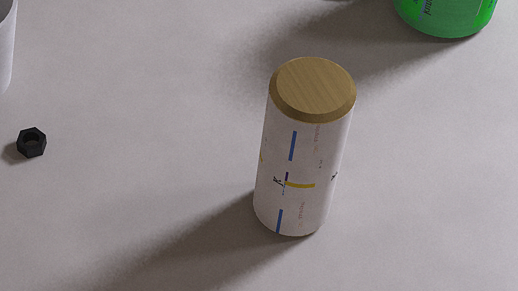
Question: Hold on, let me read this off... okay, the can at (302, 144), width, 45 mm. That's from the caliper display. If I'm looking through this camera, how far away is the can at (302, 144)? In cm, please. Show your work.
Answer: Actual span = 4.5 cm (your figure)
Opposite edges: (261, 137), (341, 155)
Span in pixels = sqrt((341 - 261)^2 + (155 - 137)^2) = 82 px
Focal length: about 1120 px
Distance = focal length * actual span / span in pixels = 1120 * 4.5 / 82 = 61.5 cm
